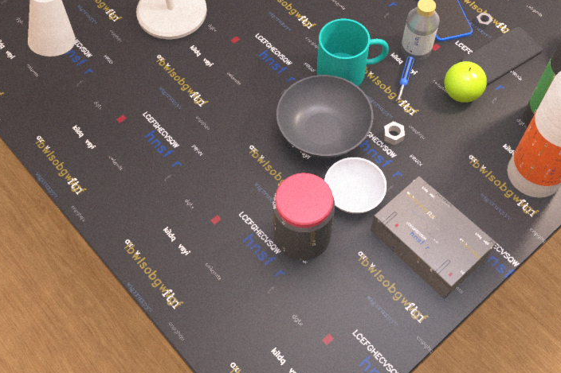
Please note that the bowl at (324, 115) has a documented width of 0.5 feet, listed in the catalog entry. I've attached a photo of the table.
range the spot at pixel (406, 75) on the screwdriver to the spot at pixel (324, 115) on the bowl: 0.5 feet
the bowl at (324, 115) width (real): 0.5 feet
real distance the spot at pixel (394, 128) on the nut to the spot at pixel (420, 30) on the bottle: 0.6 feet
